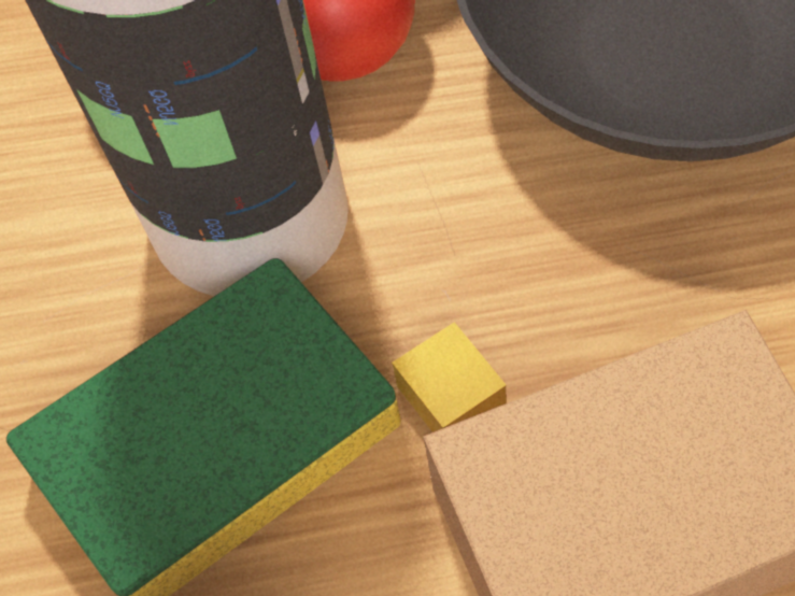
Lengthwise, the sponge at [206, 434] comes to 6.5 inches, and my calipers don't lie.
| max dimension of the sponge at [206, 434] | 6.5 inches |
